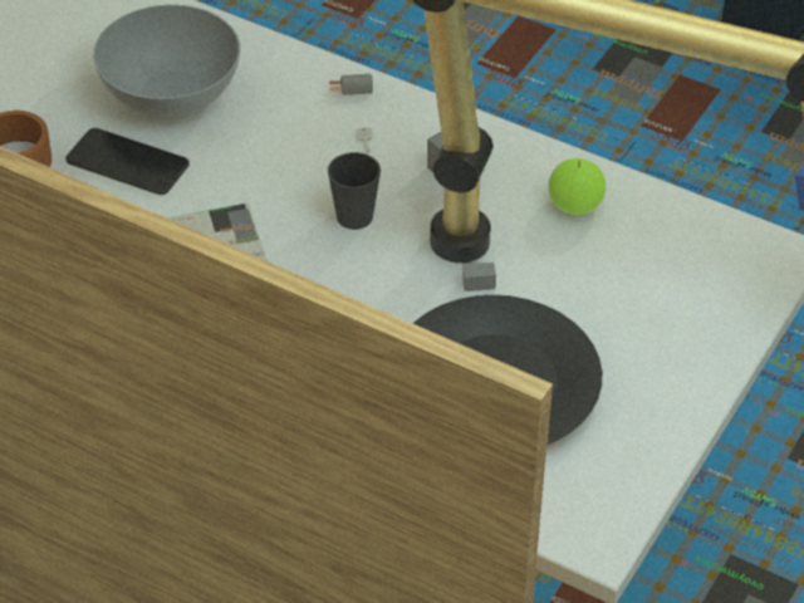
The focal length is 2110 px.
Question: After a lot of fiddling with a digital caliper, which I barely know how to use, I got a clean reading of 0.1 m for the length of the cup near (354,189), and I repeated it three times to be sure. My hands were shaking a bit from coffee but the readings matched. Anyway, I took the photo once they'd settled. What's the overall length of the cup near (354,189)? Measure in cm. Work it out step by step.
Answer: Physical size ~ 10.0 cm (your figure)
Answer: 10.0 cm
